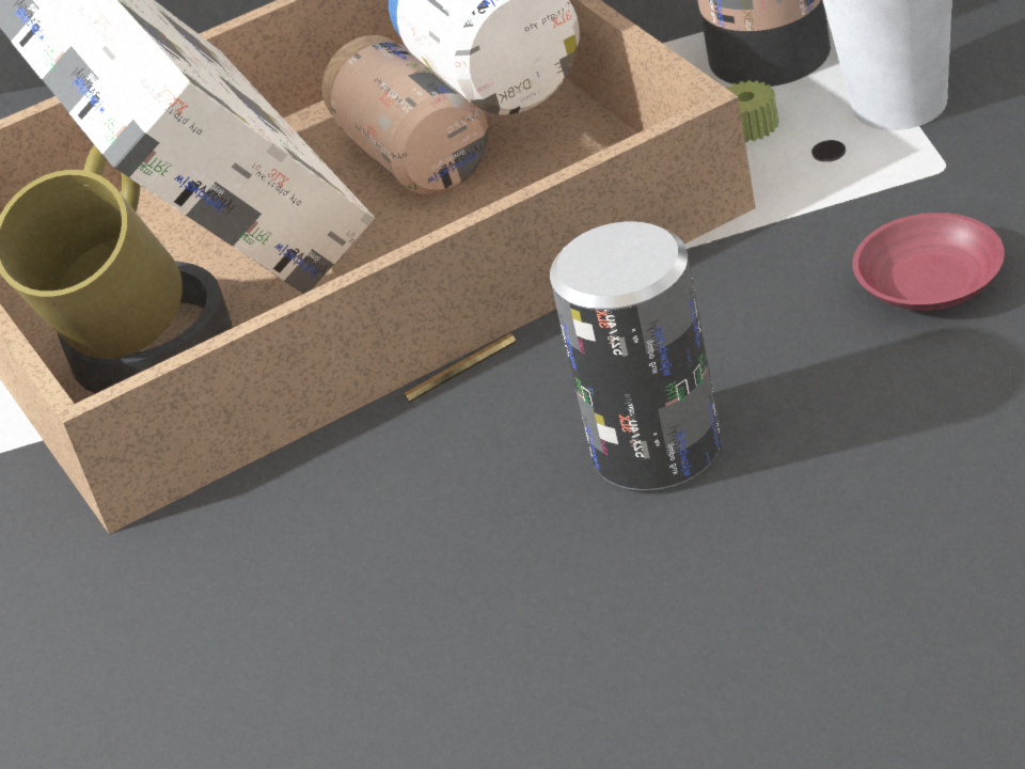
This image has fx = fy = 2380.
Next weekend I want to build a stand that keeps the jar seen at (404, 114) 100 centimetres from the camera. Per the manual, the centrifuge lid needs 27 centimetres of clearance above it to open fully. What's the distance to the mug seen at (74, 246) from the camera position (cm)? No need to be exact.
about 130 centimetres

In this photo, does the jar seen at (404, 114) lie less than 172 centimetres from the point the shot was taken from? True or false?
true

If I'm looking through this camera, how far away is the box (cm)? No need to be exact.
about 119 centimetres

